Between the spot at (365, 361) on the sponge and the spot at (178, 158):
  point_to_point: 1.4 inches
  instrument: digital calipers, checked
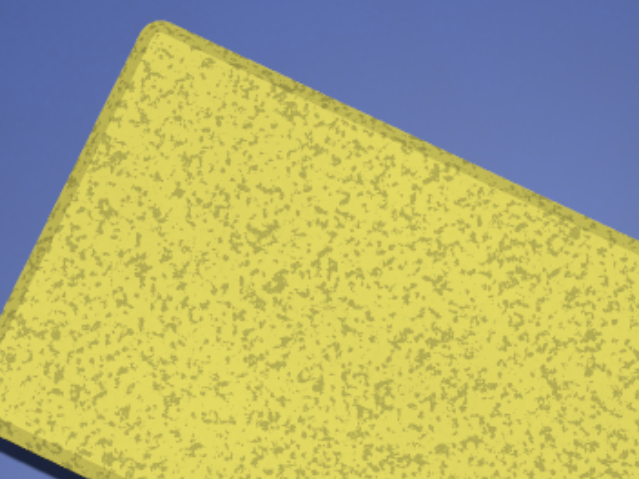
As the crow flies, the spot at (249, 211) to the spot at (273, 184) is 0.2 inches.
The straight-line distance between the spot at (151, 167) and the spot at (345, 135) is 1 inch.
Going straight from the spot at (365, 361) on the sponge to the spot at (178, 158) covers 1.4 inches.
